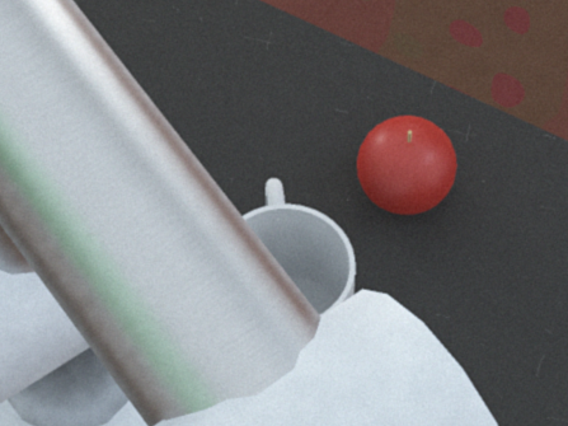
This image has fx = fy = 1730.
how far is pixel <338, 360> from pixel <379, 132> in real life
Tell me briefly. The distance from pixel <379, 132> to pixel <338, 360> is 475 mm.
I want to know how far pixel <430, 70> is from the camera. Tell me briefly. Relative to the camera, pixel <430, 70> sits at a depth of 1765 mm.
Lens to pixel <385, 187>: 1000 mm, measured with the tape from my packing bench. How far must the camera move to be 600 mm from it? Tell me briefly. That would be 400 mm.
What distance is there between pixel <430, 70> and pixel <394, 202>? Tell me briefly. The Euclidean distance from pixel <430, 70> to pixel <394, 202> measures 626 mm.
